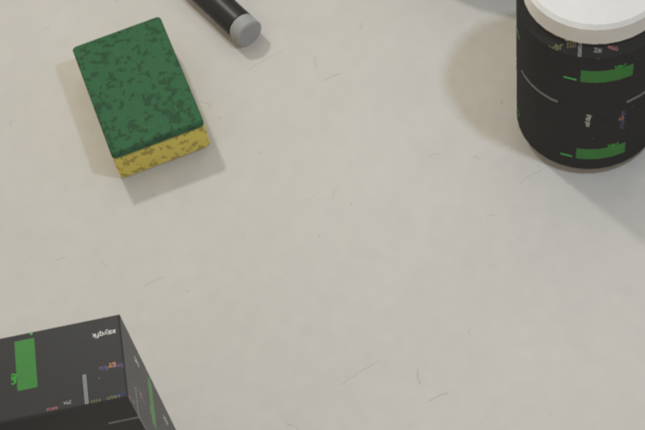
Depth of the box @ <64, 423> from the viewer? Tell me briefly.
Roughly 60.6 cm from the viewpoint.

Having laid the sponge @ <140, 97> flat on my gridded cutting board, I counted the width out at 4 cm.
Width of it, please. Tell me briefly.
4 cm wide.

